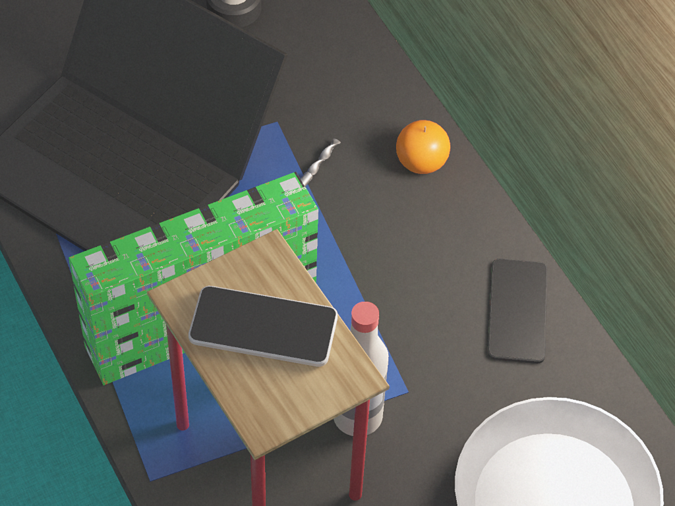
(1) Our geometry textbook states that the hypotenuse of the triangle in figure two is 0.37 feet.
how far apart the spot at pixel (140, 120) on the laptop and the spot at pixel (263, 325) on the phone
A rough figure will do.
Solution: 2 feet.
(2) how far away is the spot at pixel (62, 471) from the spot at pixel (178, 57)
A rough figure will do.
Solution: 3 feet.
